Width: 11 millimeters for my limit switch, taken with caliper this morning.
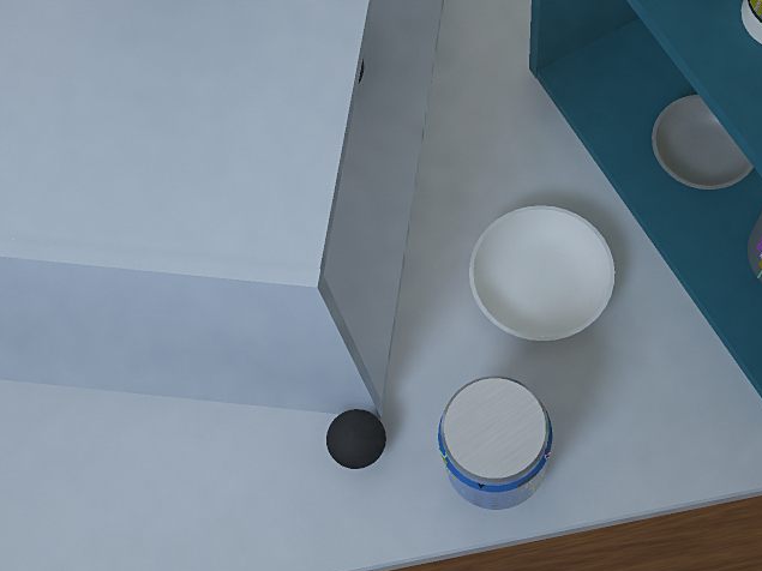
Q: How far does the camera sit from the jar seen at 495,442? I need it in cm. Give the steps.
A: Actual span ≈ 6.6 cm
Edges: (439, 443), (551, 443)
Span in the image = 551 - 439 = 112 px
Focal length ≈ 1010 px
Depth = focal length * actual span / span in the image = 1010 * 6.6 / 112 = 59.5 cm
